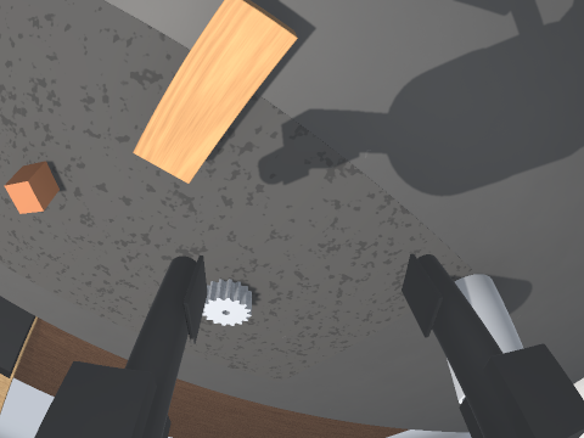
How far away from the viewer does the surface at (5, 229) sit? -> 21 cm
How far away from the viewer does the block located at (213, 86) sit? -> 13 cm
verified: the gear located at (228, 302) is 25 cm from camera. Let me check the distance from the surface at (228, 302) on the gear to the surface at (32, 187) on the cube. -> 17 cm
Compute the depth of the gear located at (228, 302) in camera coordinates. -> 25 cm
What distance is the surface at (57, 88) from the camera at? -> 15 cm
